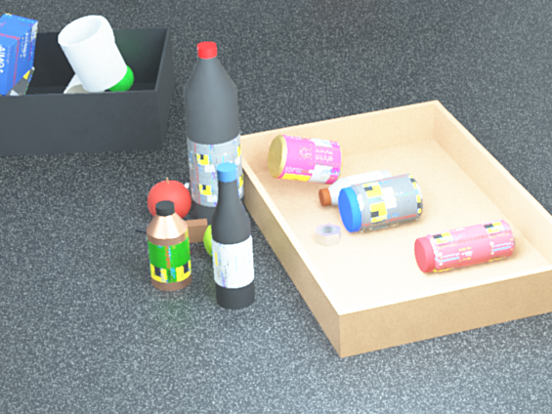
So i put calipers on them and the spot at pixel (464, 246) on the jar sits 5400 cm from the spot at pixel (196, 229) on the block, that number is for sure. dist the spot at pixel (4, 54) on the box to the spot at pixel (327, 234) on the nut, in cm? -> about 74 cm
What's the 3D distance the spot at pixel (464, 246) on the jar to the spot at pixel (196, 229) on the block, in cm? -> I think there's been a mix-up: it looks like 44 cm, not 5400 cm.
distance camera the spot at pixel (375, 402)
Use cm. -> about 212 cm
